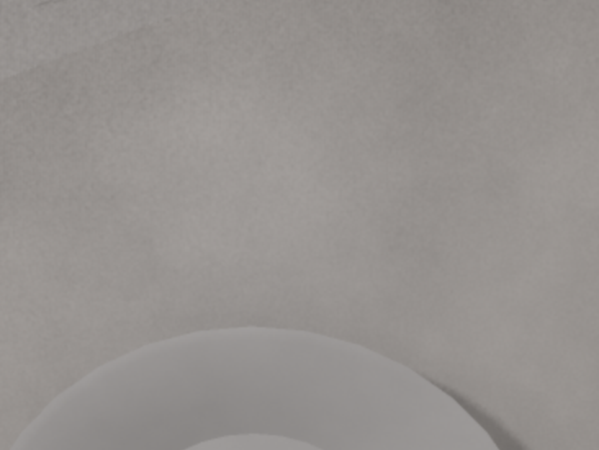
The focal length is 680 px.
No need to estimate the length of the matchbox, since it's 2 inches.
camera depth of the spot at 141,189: 6.7 inches
